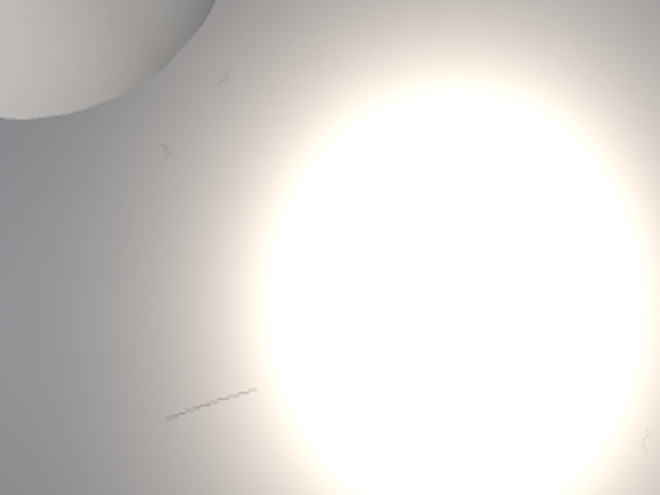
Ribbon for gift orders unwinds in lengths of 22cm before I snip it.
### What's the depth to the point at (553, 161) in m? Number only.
0.123

